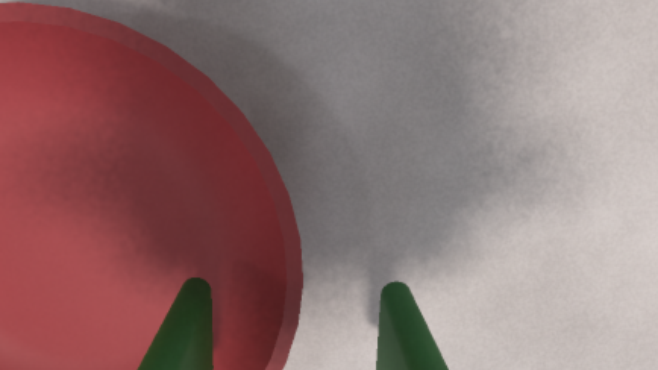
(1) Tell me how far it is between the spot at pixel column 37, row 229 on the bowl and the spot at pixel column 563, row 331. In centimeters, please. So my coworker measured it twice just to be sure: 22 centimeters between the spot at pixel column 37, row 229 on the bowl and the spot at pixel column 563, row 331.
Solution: I get 22 cm.
